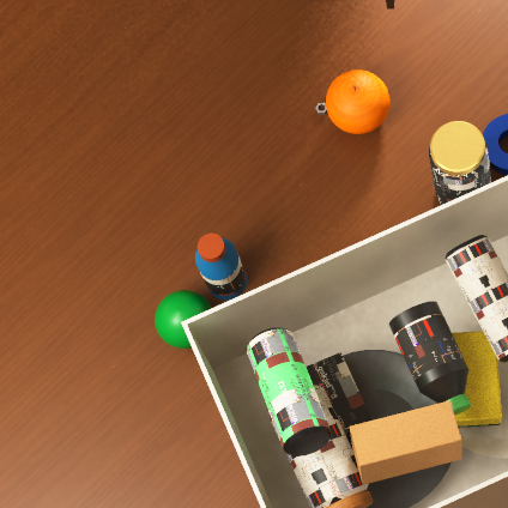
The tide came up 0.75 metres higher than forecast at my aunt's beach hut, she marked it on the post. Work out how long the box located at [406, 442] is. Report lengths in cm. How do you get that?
Depth ≈ 220.0 cm
Endpoints: (354, 455), (458, 429)
Span in the image = √((458 − 354)² + (455 − 429)²) = 107 px
Focal length ≈ 2110 px
Actual span = depth × span in the image / focal length = 220.0 × 107 / 2110 = 11.2 cm
